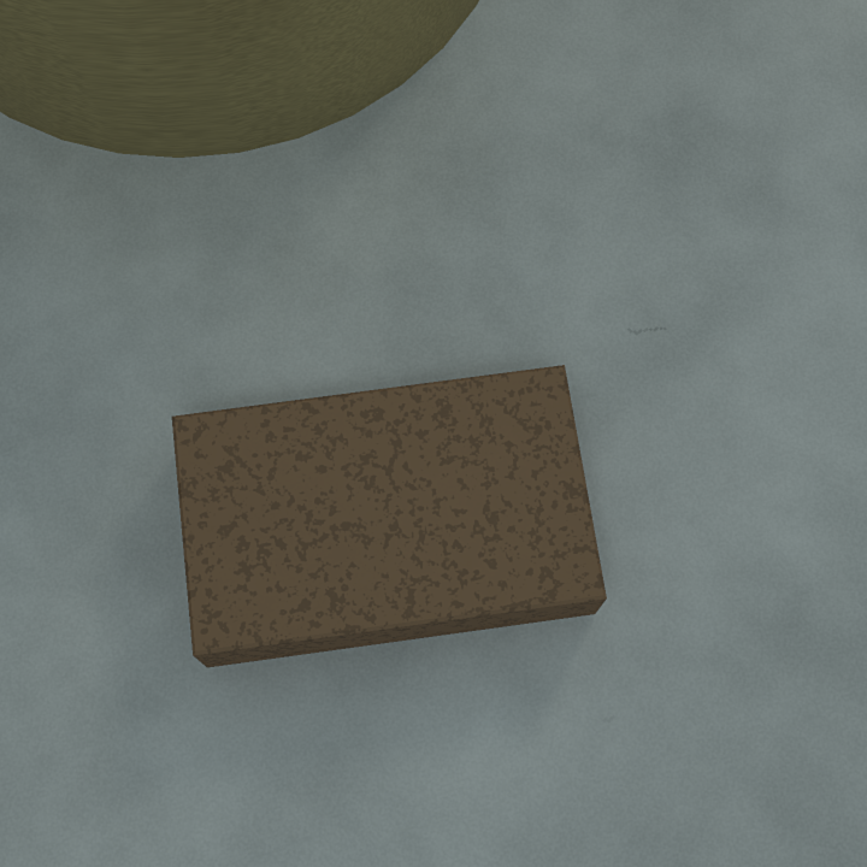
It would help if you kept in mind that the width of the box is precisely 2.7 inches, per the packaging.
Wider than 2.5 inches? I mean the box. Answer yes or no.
yes

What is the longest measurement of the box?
about 4.3 inches

